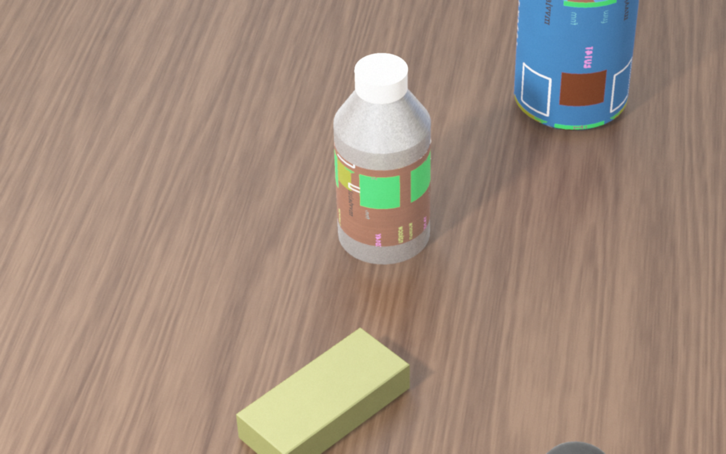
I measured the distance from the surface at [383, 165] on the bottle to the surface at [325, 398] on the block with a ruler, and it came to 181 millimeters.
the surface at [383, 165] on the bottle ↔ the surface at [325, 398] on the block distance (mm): 181
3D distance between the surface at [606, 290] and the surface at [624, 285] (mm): 15
